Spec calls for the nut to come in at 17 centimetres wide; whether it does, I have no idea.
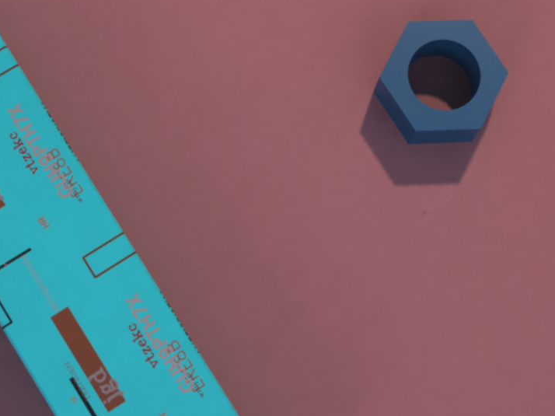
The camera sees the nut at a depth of 55 centimetres.
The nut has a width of 4 centimetres.
